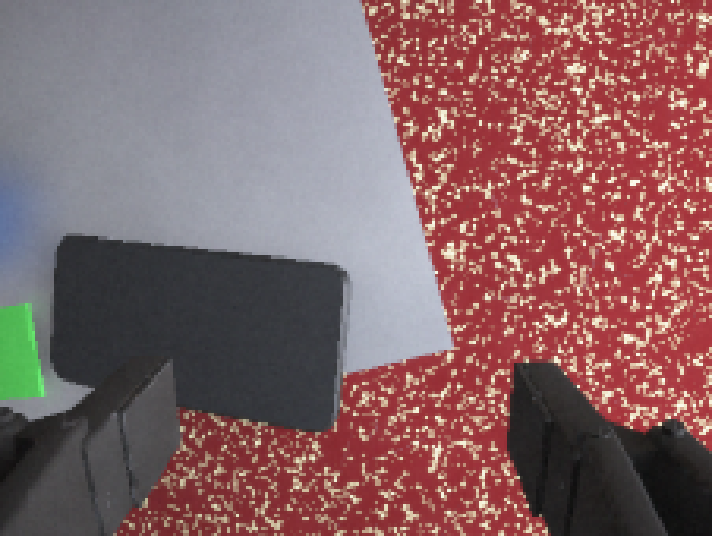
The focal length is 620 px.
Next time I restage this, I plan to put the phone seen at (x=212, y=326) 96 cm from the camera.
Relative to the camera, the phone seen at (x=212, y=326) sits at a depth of 26 cm.
